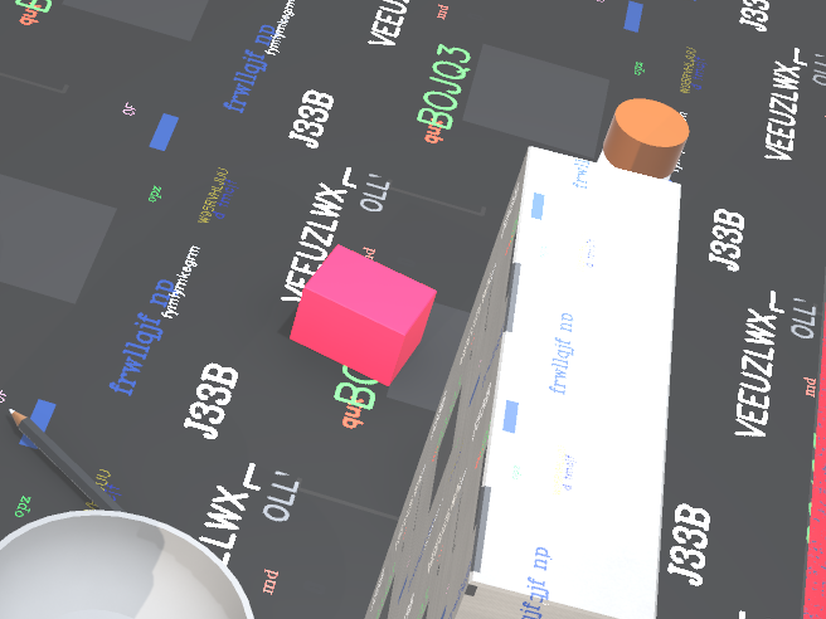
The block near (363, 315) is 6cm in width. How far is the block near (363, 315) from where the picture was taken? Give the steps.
Real span ≈ 6.0 cm (from the question)
Opposite edges: (304, 287), (419, 341)
Span in the image = √((419 − 304)² + (341 − 287)²) = 127 px
Focal length ≈ 2320 px
Distance = focal length × real span ÷ span in the image = 2320 × 6.0 ÷ 127 = 109.6 cm
